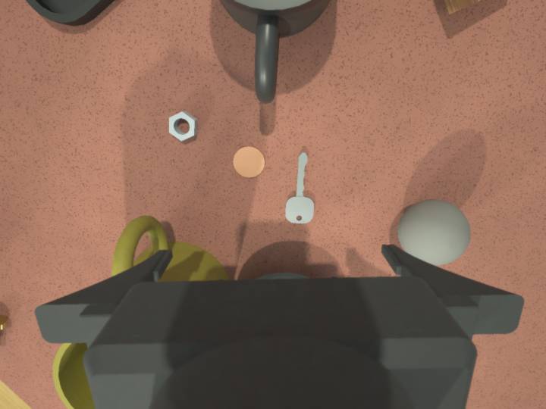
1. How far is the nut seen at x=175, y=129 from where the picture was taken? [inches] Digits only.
8.5
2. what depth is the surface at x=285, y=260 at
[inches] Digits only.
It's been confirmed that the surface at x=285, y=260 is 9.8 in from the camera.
9.8
